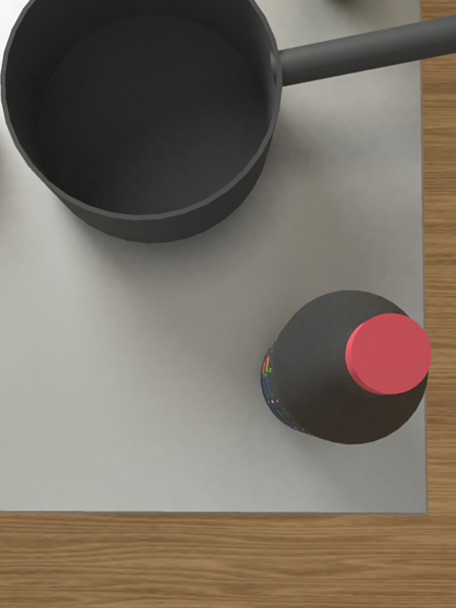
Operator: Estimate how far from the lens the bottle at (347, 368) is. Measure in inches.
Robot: 14.8
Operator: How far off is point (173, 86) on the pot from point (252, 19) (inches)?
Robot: 3.7
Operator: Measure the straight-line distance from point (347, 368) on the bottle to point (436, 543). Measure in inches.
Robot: 36.7
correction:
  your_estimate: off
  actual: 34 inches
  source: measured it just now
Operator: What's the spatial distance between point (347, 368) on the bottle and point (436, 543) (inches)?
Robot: 34
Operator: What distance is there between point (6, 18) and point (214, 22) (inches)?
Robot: 5.5
